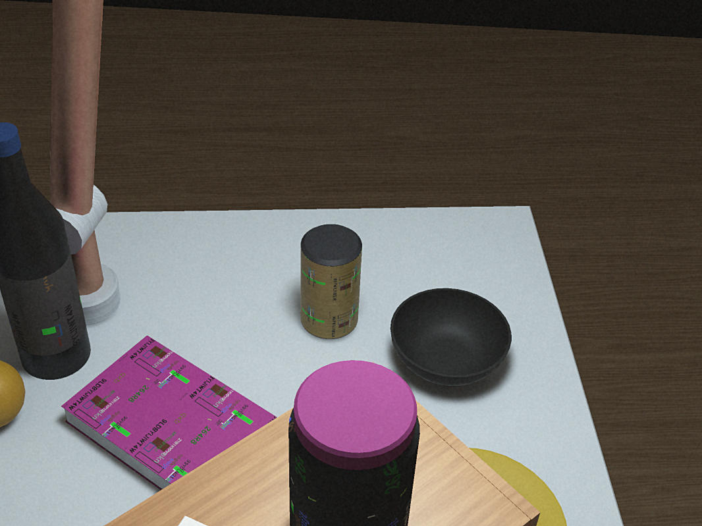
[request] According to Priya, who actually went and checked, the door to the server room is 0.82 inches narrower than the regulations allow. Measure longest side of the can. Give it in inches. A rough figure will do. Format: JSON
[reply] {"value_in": 5}
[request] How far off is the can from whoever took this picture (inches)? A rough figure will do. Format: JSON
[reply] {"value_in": 42}
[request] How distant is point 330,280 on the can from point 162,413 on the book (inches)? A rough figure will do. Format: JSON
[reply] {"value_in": 9}
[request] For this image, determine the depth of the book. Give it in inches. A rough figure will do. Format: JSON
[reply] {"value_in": 40}
